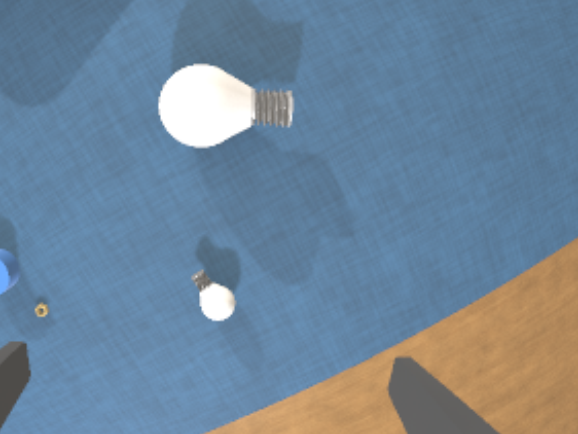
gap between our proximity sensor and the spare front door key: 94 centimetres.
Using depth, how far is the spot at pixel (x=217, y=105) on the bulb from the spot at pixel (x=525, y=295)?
Around 109 centimetres

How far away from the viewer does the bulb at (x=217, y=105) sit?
Around 26.8 centimetres

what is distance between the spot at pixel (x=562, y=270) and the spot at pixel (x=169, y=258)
Around 113.7 centimetres

